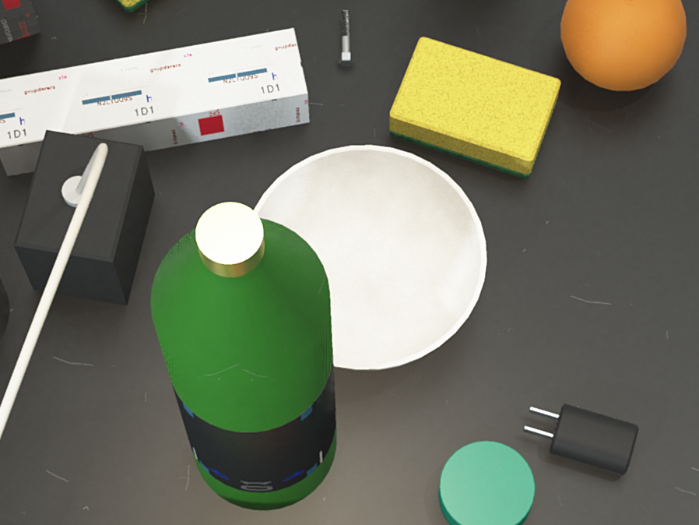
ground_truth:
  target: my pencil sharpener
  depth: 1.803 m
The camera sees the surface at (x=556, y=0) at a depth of 1.208 m.
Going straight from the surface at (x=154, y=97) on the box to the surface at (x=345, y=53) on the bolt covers 0.135 m.
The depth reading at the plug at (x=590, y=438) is 1.065 m.
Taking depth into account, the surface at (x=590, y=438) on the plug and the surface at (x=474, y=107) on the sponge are 0.227 m apart.
